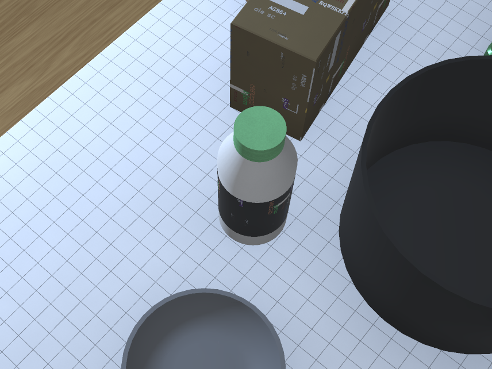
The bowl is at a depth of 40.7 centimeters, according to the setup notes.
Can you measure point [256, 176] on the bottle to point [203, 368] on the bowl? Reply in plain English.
It comes to 13 centimeters.

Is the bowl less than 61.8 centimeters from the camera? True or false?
True

